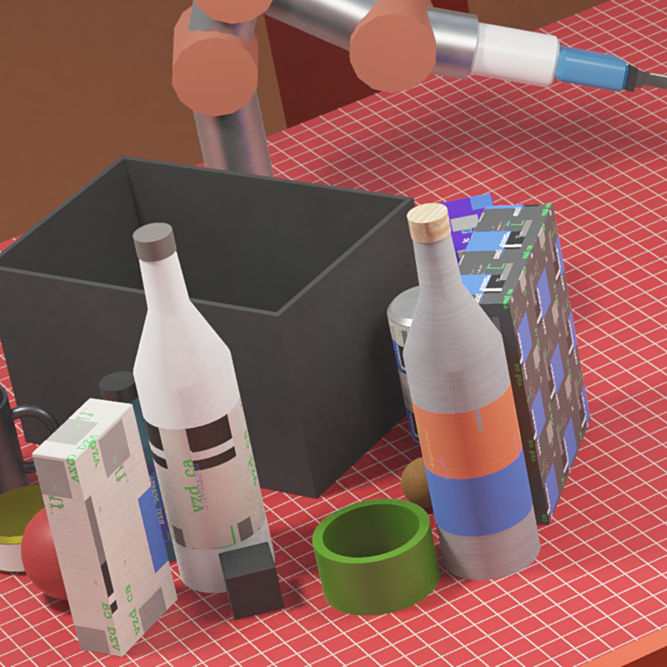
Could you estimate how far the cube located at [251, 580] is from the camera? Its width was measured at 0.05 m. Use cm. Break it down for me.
Real span: about 5.0 cm (your figure)
Edge pixels: (226, 586), (277, 574)
Apparent span = sqrt((277 - 226)^2 + (586 - 574)^2) = 52 px
Focal length: about 4270 px
Distance from the camera = focal length * real span / apparent span = 4270 * 5.0 / 52 = 410.6 cm
